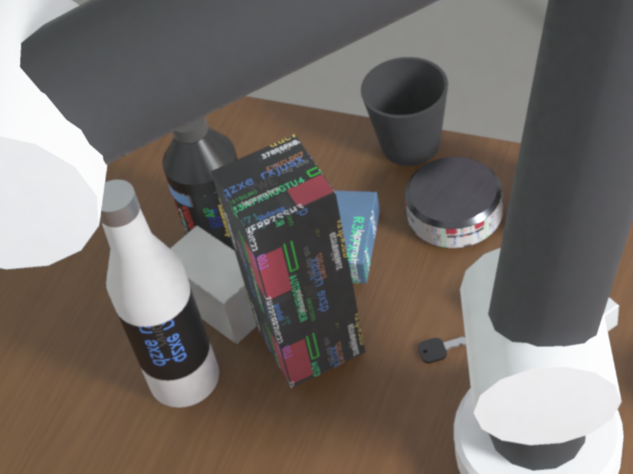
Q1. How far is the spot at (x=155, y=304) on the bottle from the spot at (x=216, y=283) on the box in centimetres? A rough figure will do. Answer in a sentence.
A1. I get 11 cm.

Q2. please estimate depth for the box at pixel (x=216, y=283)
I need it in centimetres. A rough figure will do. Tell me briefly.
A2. Roughly 103 cm.

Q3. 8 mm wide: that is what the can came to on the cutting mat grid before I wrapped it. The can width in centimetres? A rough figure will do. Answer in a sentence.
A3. Roughly 8 cm. The 8 mm figure must have the wrong number or unit.

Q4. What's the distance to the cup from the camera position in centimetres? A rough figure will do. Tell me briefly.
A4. 118 cm.

